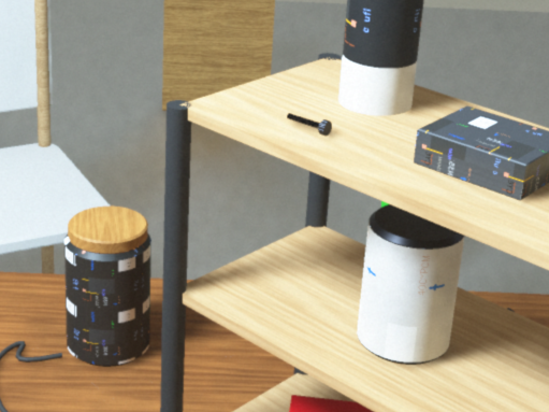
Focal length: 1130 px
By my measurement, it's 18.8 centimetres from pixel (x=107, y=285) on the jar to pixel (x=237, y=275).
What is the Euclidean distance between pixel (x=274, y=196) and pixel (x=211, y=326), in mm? 2110 mm
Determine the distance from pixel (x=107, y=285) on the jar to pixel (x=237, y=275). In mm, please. 188 mm
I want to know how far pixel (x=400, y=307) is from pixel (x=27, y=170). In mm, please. 1606 mm
